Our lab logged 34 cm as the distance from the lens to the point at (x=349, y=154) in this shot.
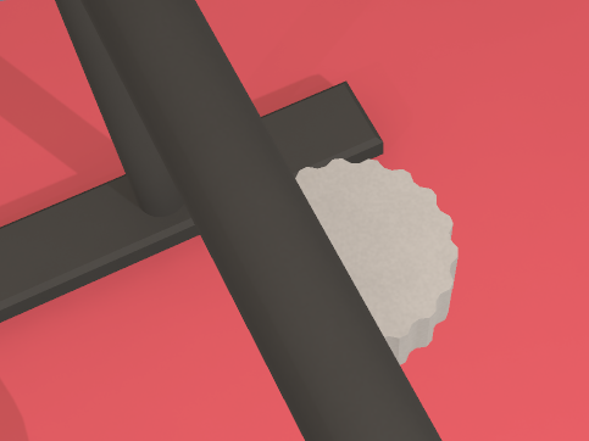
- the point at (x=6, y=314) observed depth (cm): 32.7
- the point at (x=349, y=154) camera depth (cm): 34
